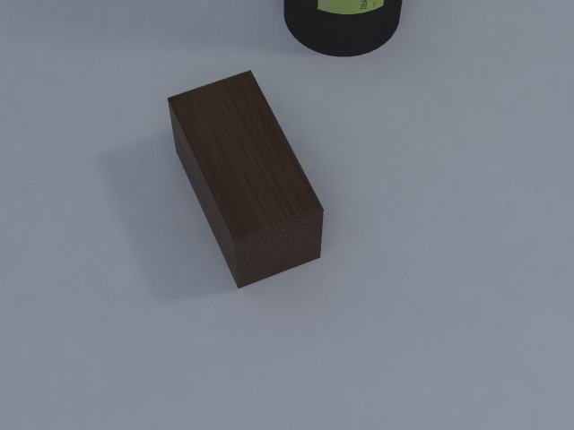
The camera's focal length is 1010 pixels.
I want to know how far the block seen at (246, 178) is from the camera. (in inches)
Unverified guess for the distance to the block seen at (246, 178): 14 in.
20.7 in
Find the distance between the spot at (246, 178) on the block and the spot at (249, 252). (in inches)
1.5 in
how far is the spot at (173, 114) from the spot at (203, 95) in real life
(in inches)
0.8 in
